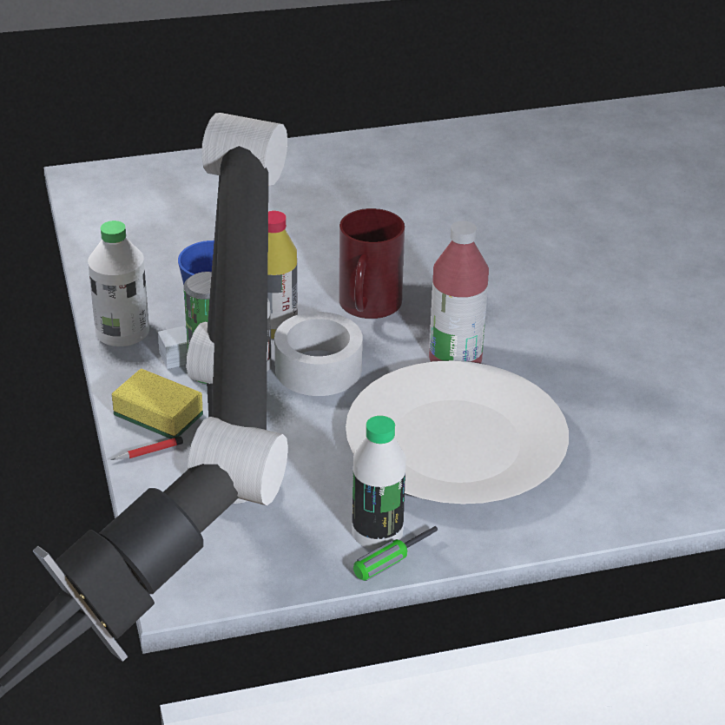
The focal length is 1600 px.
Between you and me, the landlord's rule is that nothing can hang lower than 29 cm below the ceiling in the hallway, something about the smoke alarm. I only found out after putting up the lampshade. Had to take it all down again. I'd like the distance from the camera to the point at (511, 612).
The depth is 281 cm.
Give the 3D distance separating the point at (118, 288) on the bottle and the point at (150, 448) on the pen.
~22 cm
